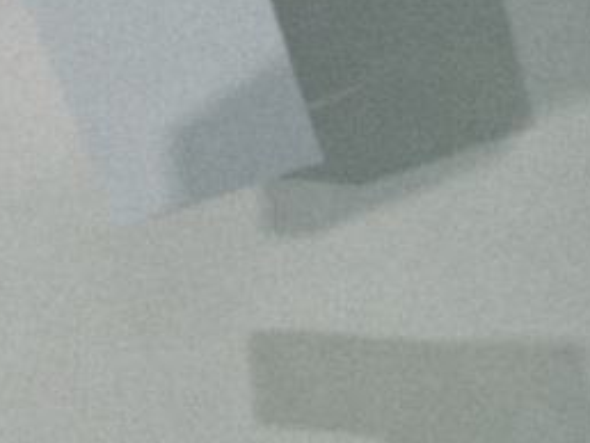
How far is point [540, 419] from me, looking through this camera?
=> About 18.4 centimetres from the camera.
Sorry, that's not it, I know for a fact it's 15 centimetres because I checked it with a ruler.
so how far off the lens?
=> It's 15 centimetres away.
